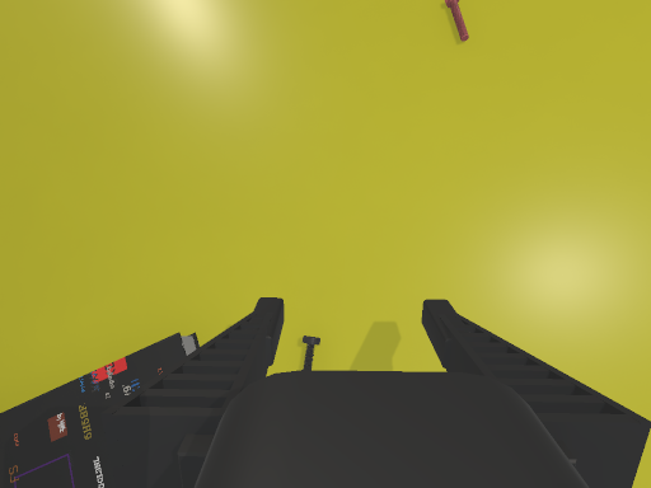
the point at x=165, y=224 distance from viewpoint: 23.3cm.
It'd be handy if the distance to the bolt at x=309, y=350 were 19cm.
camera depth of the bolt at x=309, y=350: 19.3cm.
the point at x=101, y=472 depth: 18.3cm.
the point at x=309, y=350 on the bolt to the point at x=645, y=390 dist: 15.9cm.
